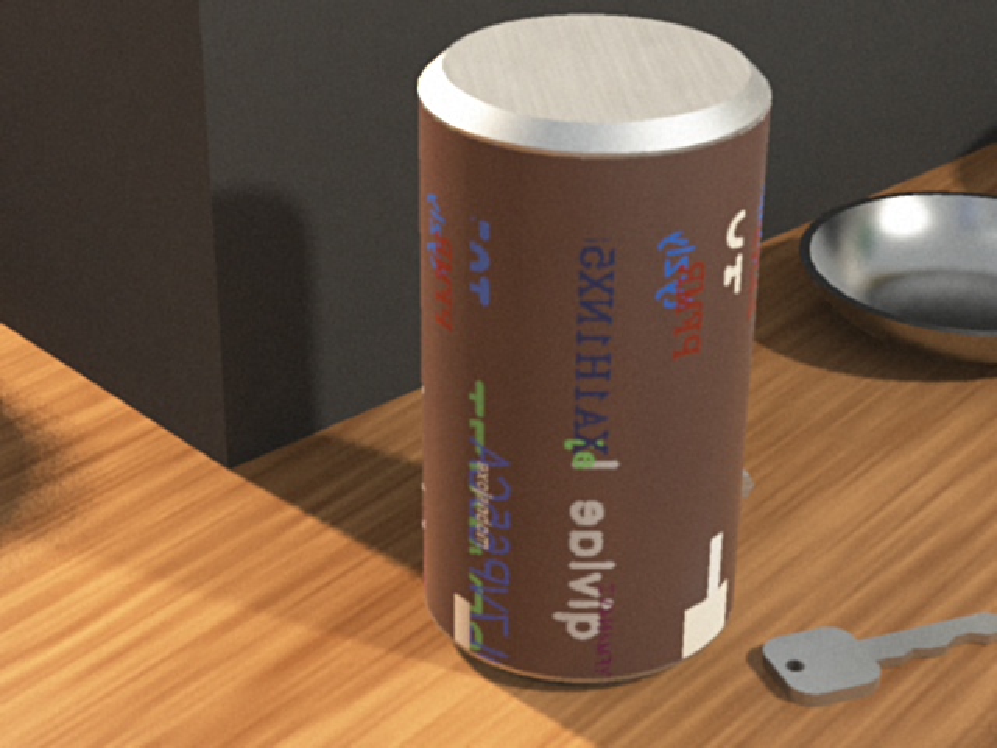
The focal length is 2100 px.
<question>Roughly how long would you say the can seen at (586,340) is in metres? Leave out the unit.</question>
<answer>0.133</answer>
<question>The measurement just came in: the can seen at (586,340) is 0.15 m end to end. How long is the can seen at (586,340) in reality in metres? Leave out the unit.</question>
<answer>0.15</answer>
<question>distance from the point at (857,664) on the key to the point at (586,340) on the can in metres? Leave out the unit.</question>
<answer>0.11</answer>
